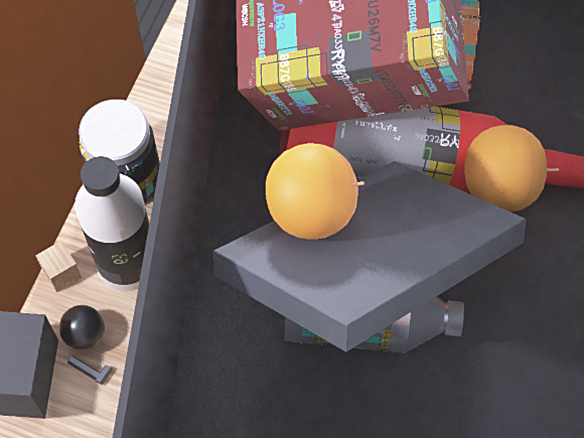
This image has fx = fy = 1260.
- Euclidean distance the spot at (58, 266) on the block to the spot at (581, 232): 47.7 centimetres
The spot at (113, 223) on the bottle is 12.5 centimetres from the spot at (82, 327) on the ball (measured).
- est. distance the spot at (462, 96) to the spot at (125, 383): 40.1 centimetres
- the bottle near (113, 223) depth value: 111.3 centimetres
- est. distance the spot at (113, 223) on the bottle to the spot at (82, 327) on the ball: 12.5 centimetres
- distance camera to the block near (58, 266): 121.5 centimetres
